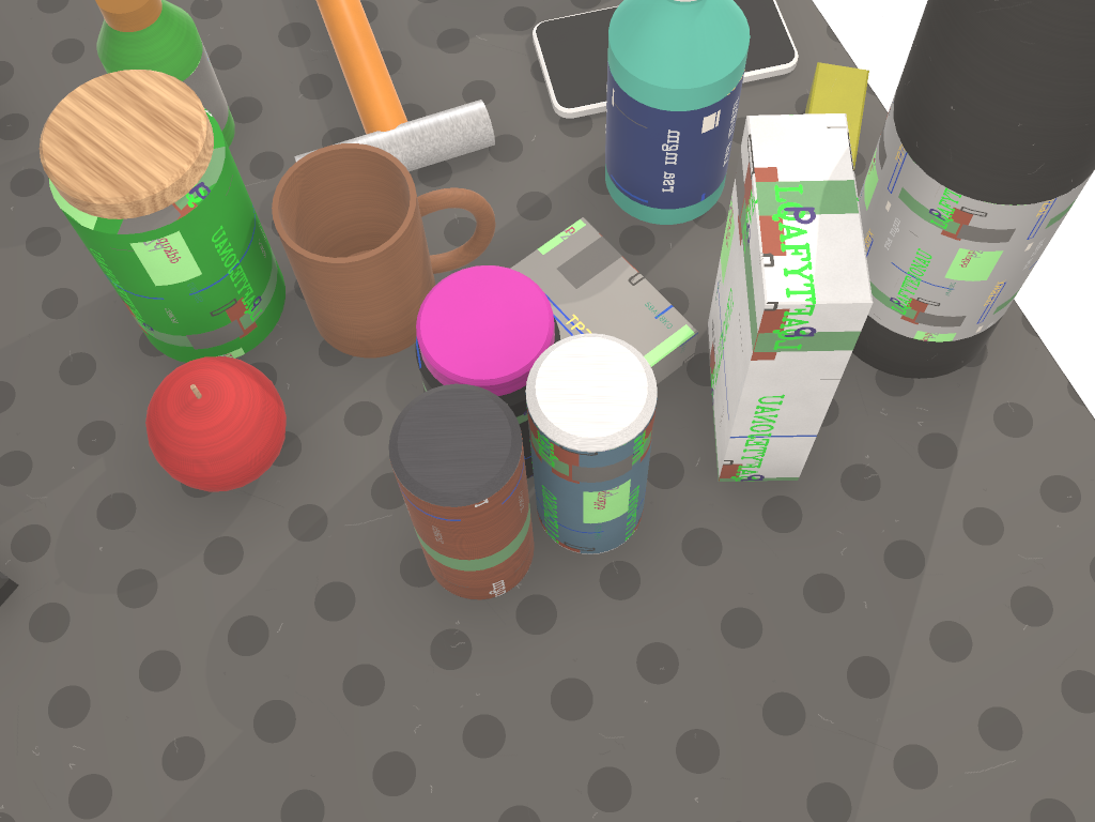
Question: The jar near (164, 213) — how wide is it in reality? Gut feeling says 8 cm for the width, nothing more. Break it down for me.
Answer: Distance from the camera ≈ 55.5 cm
Opposite edges: (98, 262), (237, 169)
Size in pixels = √((237 - 98)² + (262 - 169)²) = 167 px
Focal length ≈ 1210 px
Physical size = distance from the camera · size in pixels / focal length = 55.5 · 167 / 1210 = 7.7 cm
